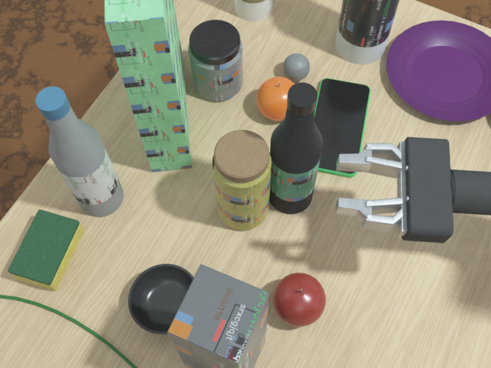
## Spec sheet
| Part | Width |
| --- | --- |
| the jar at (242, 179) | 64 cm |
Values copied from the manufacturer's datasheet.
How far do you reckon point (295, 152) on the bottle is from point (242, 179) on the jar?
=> That's roughly 66 mm.
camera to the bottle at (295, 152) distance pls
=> It's about 674 mm away.
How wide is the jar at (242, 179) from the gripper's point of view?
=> I think there's been a mix-up: it looks like 64 mm, not 64 cm.
